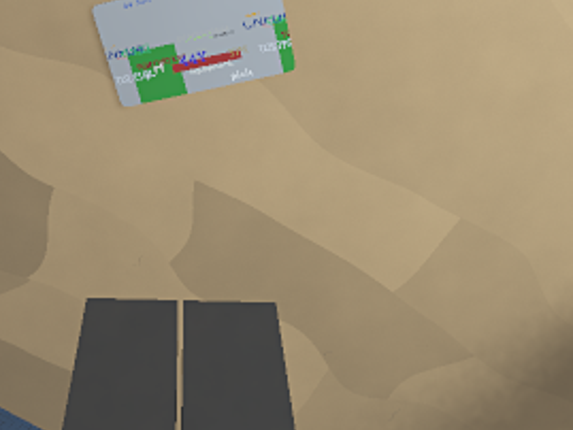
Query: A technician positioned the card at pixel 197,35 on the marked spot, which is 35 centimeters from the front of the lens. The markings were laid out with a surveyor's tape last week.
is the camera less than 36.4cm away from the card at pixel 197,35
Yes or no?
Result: yes
